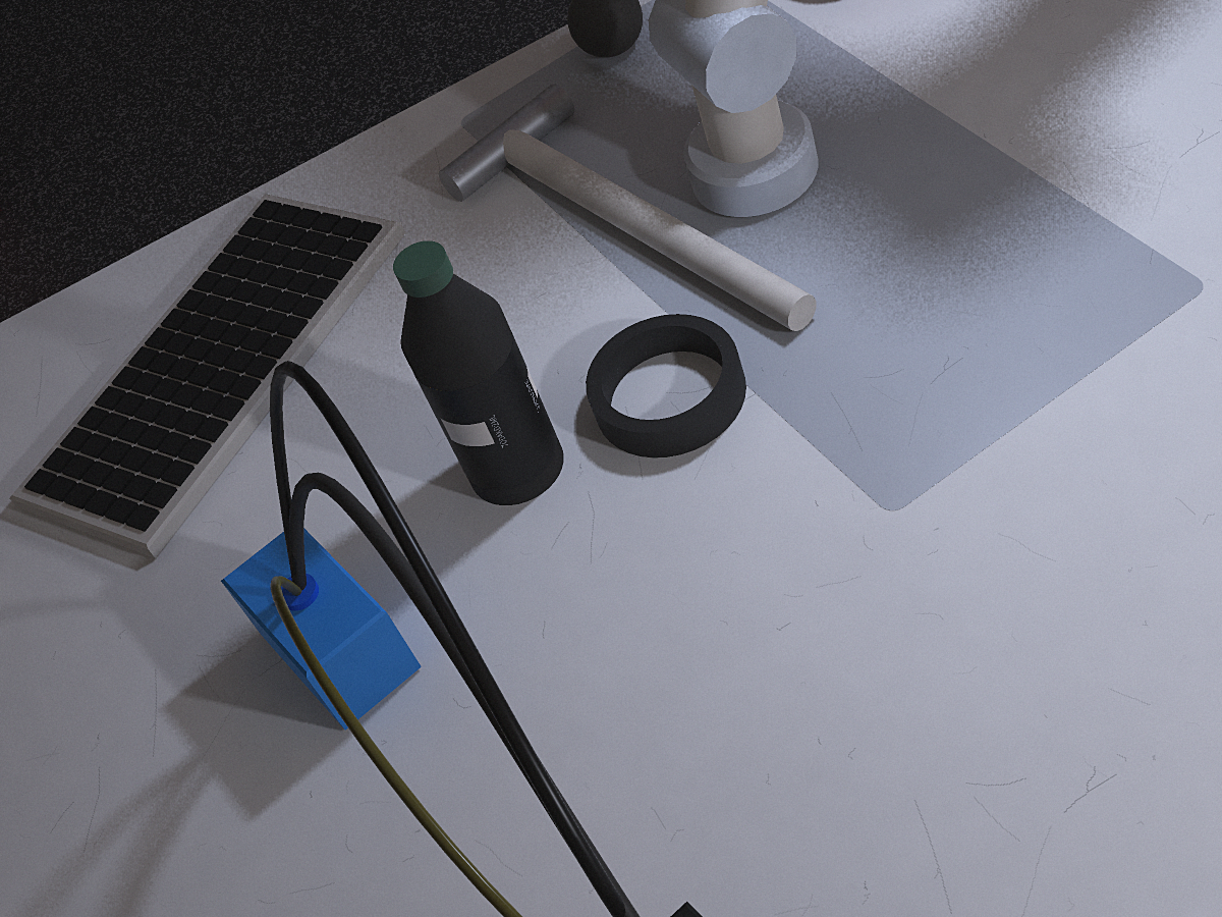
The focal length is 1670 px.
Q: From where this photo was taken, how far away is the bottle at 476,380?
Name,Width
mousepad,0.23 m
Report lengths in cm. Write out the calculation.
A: True size ≈ 5.9 cm
Edges: (425, 395), (518, 348)
Size in the image = √((518 - 425)² + (395 - 348)²) = 104 px
Depth = focal length × true size / size in the image = 1670 × 5.9 / 104 = 94.7 cm
